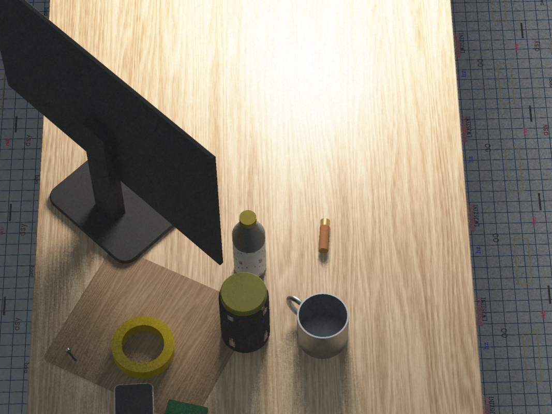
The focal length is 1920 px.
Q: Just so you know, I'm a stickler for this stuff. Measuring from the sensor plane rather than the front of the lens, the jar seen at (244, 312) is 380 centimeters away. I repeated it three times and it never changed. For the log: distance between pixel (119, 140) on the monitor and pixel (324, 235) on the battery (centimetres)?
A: 51 centimeters
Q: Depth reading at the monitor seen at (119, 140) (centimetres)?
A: 386 centimeters
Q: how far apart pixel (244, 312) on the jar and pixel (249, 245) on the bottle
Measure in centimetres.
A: 17 centimeters
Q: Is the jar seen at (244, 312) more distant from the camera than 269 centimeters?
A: Yes
